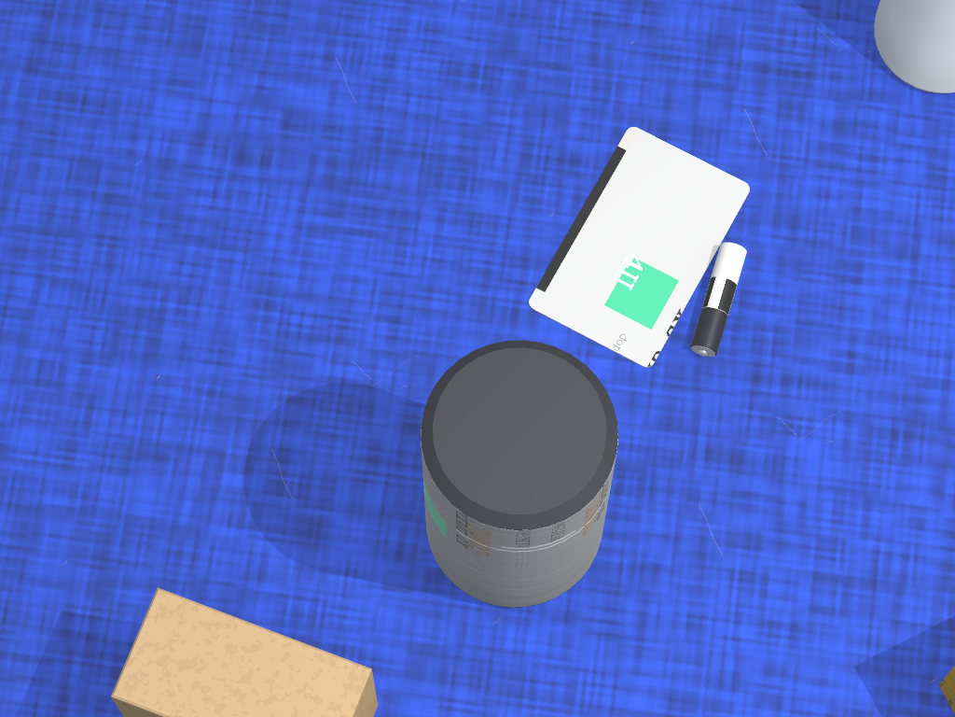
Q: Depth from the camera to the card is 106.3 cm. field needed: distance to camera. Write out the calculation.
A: Distance from the camera = 106.3 cm (from the question)
No estimate is needed, so the answer is 106.3 cm.
